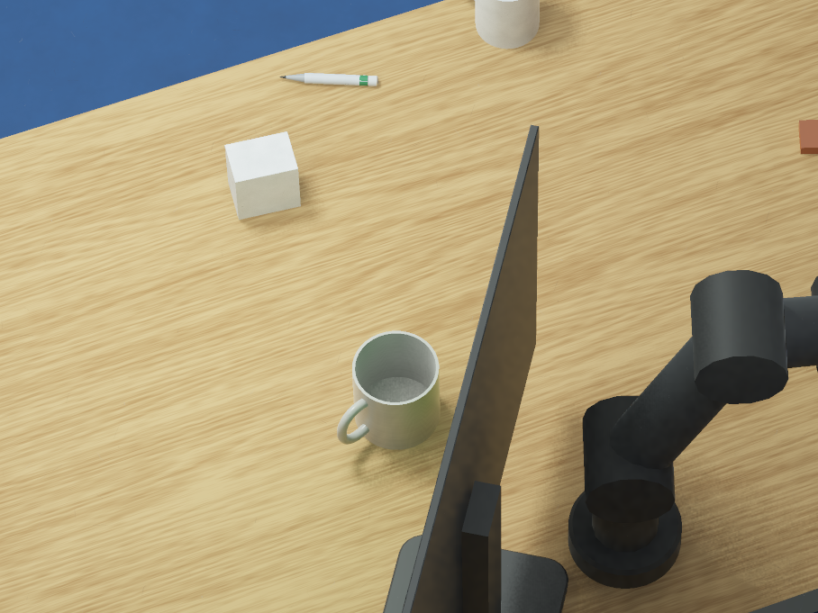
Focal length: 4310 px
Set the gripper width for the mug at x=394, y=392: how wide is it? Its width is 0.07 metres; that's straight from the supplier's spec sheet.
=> 0.07 metres
